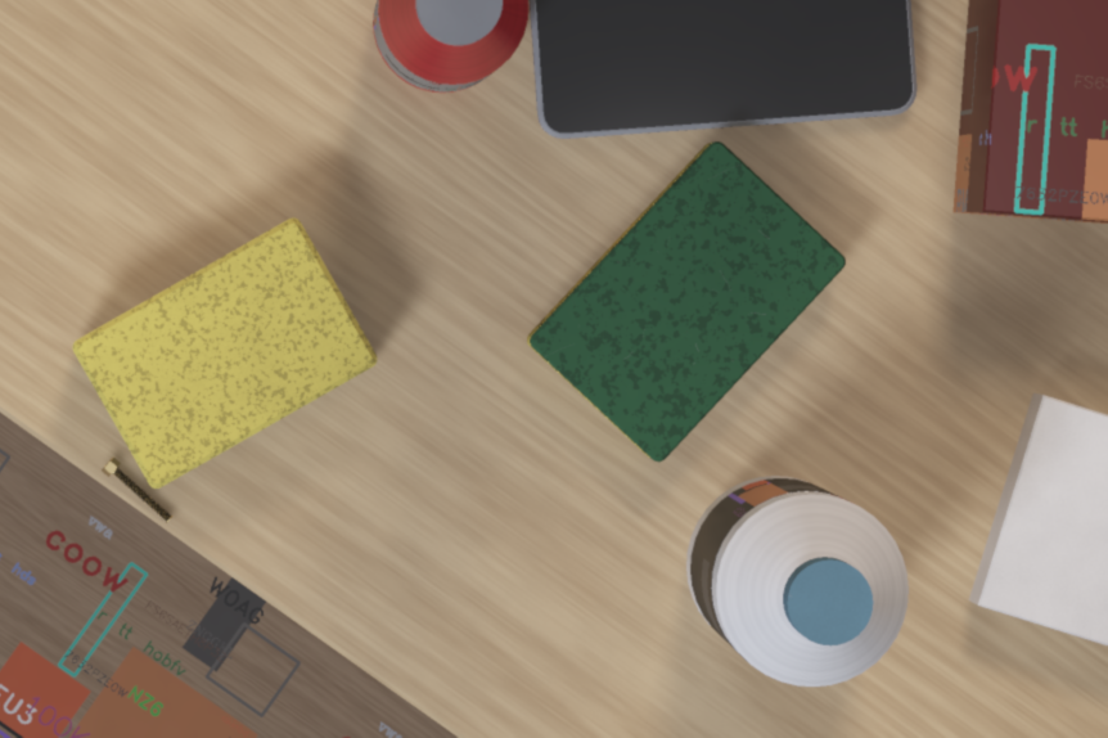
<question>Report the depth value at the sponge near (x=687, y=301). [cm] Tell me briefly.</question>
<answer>The sponge near (x=687, y=301) is at a depth of 147 centimetres.</answer>
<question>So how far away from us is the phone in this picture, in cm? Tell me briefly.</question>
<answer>Seen from the camera, the phone lies at a depth of 148 centimetres.</answer>
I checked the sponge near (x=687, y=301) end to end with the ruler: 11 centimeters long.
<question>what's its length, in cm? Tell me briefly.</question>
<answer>The span of the sponge near (x=687, y=301) along its longest direction is 11 centimetres.</answer>
